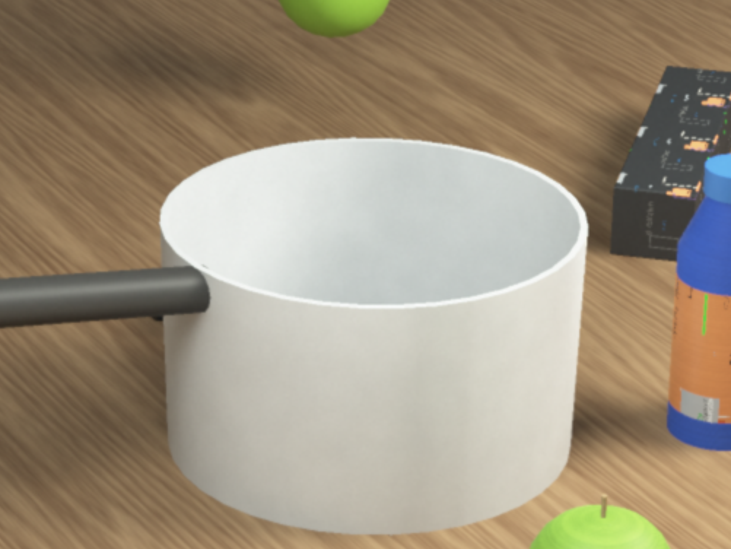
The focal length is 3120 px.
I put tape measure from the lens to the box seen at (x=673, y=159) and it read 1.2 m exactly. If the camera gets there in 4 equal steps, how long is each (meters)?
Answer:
0.3 m
